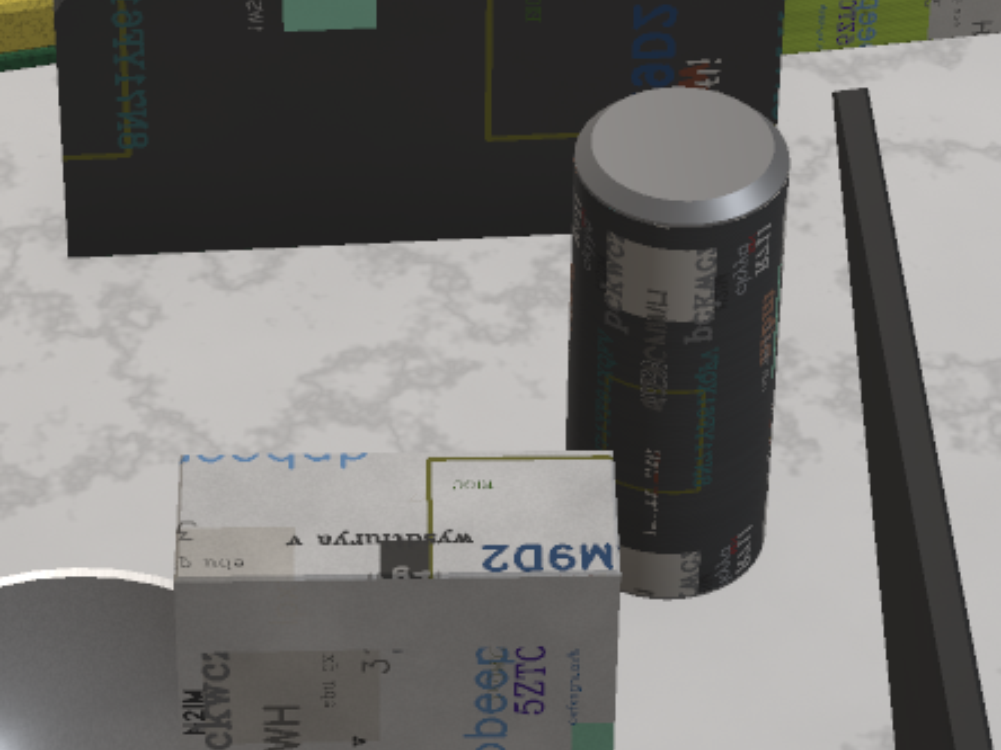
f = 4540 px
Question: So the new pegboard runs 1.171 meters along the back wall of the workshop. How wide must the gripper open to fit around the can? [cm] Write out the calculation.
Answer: Depth ≈ 113.6 cm
Endpoints: (568, 340), (776, 346)
Apparent size = √((776 − 568)² + (346 − 340)²) = 208 px
True size = depth × apparent size ÷ focal length = 113.6 × 208 ÷ 4540 = 5.2 cm
